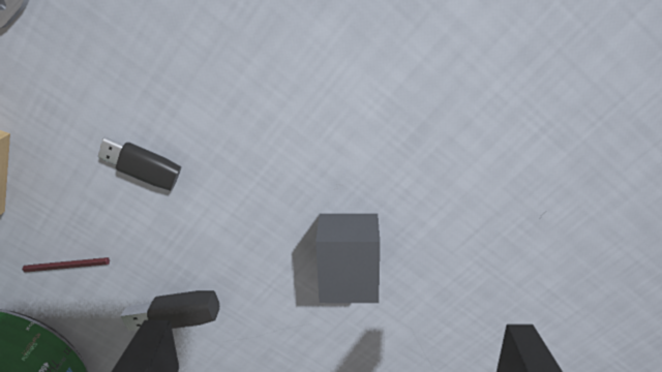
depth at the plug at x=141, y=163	6.3 inches.
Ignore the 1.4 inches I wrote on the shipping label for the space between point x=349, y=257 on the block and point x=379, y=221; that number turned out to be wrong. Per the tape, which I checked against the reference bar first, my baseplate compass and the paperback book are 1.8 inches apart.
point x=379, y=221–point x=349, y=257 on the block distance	0.8 inches.
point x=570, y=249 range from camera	6.9 inches.
